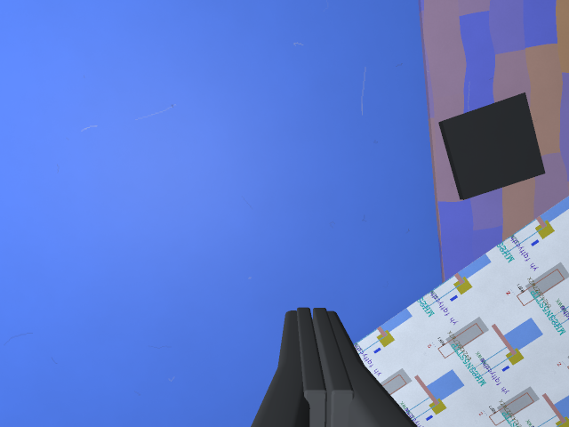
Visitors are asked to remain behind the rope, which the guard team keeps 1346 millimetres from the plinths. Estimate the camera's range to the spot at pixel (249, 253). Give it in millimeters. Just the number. 185
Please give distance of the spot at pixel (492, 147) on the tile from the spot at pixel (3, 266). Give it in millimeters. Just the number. 347
